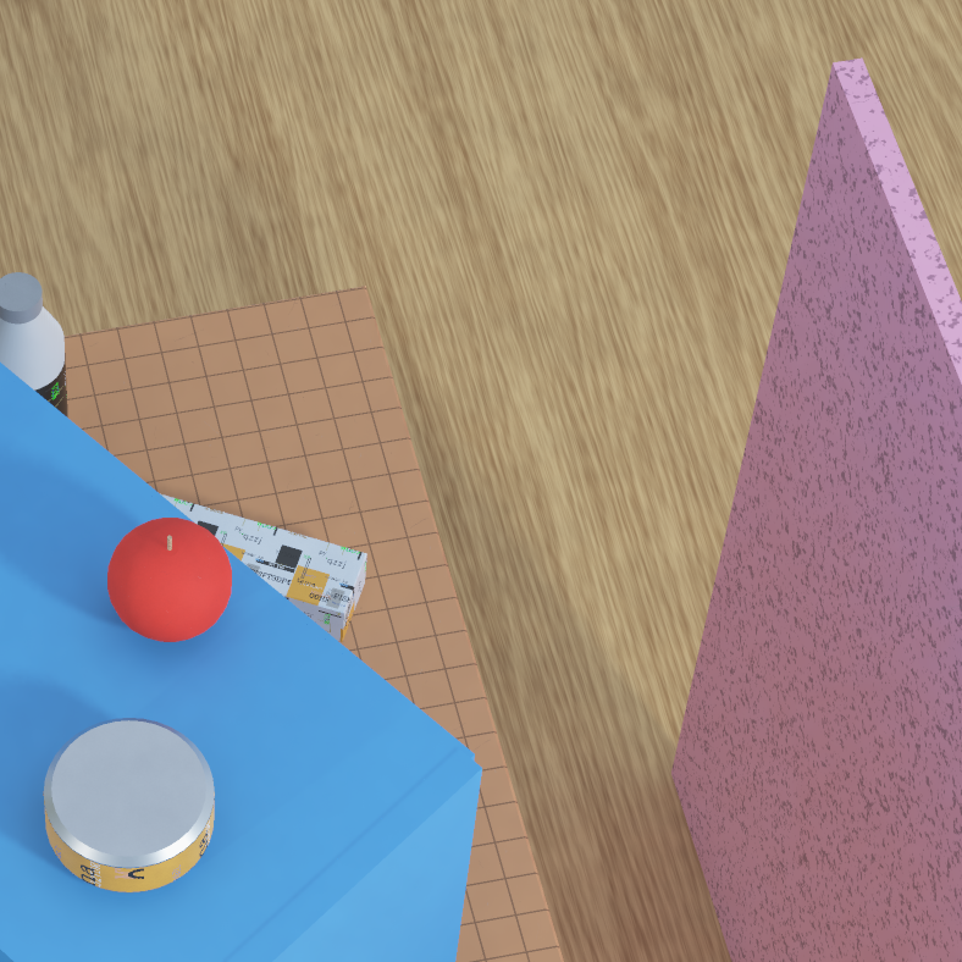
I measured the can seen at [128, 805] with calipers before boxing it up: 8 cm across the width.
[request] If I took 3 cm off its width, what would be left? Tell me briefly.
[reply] It works out to 5 cm.
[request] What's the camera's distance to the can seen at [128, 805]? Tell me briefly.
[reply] The camera is 170 cm from the can seen at [128, 805].
